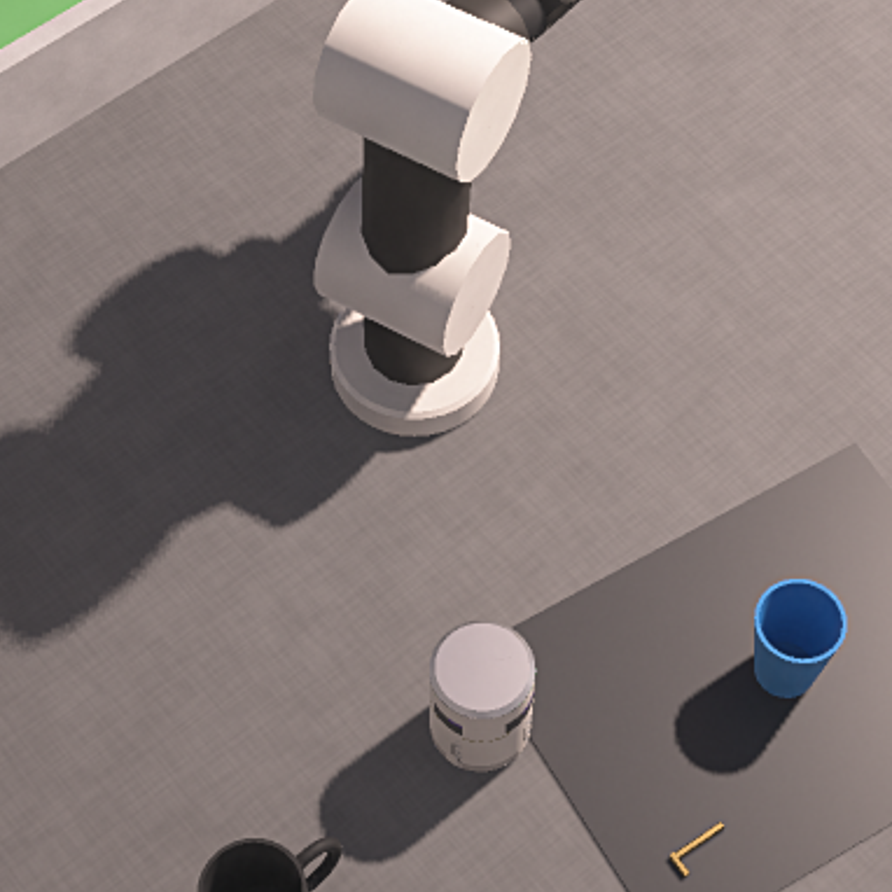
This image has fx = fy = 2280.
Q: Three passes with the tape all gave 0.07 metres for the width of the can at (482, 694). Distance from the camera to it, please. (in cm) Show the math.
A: Physical size = 7.0 cm (as stated)
Edge pixels: (430, 697), (531, 697)
Apparent size = 531 - 430 = 101 px
Distance = focal length * physical size / apparent size = 2280 * 7.0 / 101 = 158.0 cm
